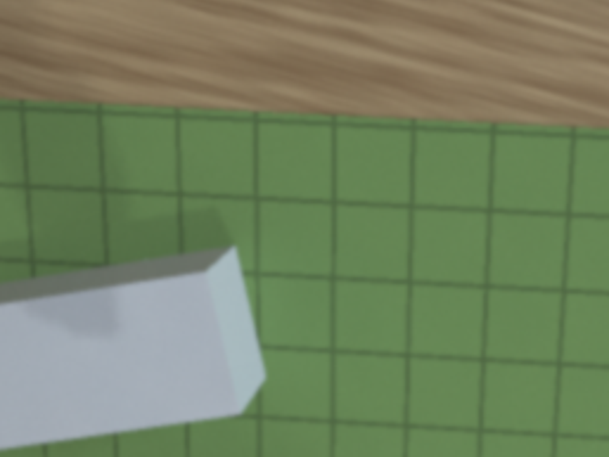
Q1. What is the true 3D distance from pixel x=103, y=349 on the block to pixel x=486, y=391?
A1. 5.9 cm.

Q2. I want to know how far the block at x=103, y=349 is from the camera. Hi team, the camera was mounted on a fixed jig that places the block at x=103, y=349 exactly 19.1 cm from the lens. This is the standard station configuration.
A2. 19.1 cm.

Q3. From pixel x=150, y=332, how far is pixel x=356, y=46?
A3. 5.2 cm.

